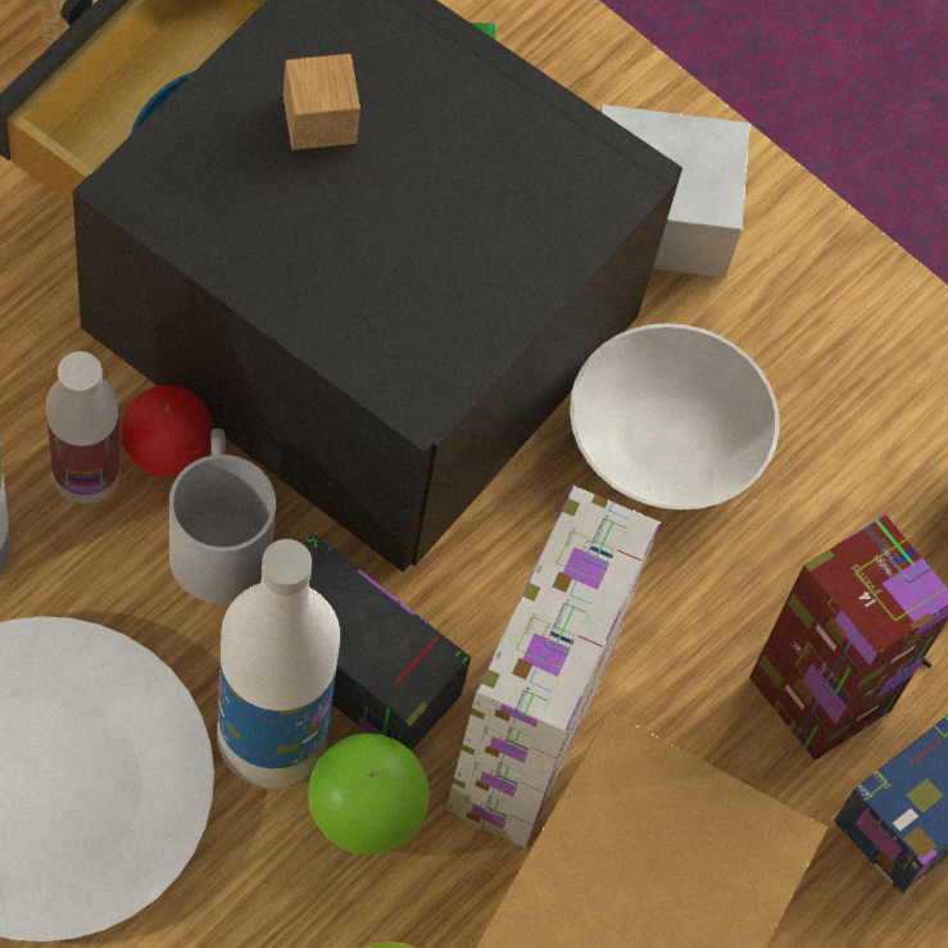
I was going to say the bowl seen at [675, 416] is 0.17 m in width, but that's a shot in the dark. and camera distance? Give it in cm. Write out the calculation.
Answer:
Physical size ≈ 14.8 cm
Edge pixels: (571, 416), (778, 416)
Size in the image = 778 − 571 = 207 px
Focal length ≈ 2900 px
Depth = focal length × physical size ÷ size in the image = 2900 × 14.8 ÷ 207 = 207.3 cm
